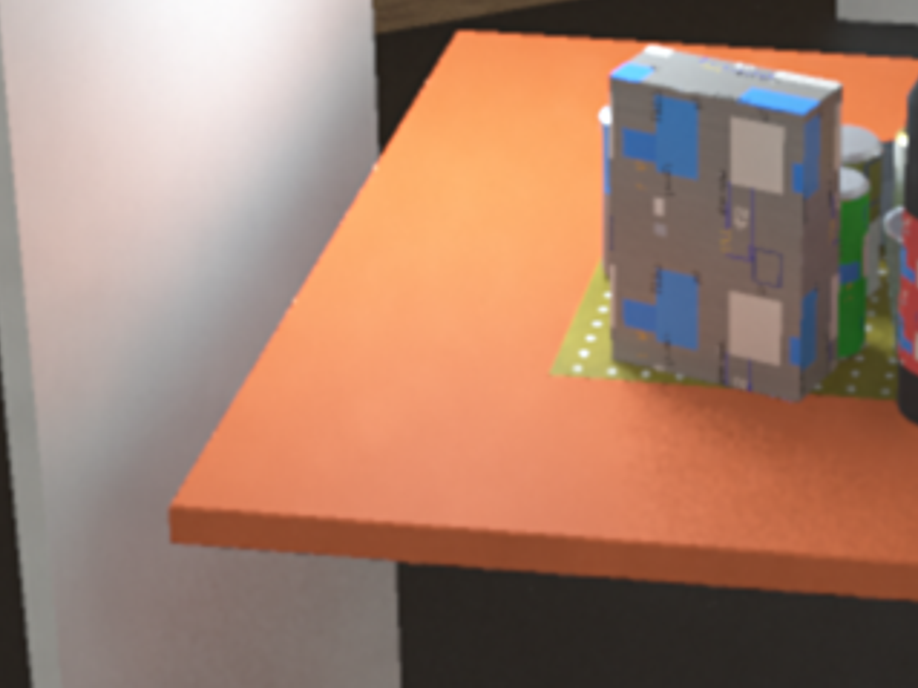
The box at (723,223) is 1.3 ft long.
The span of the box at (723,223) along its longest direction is 1.3 ft.
